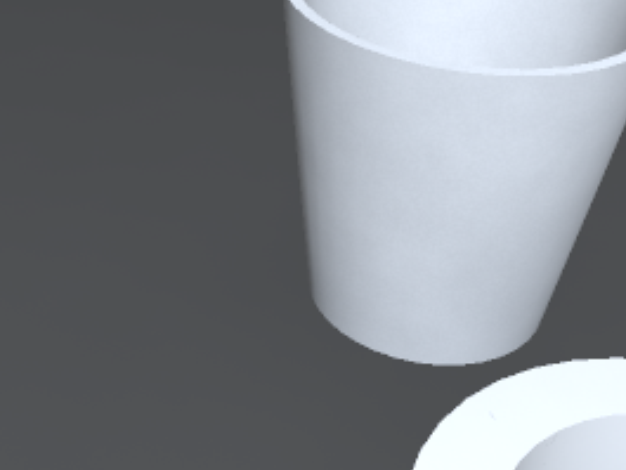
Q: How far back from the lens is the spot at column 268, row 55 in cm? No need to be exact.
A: Somewhere near 44 centimeters.
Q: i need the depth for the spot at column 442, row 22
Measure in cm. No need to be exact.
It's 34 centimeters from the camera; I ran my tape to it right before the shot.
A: The camera is 34 centimeters from the spot at column 442, row 22.
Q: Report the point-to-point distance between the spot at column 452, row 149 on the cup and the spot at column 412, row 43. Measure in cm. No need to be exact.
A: 8 centimeters
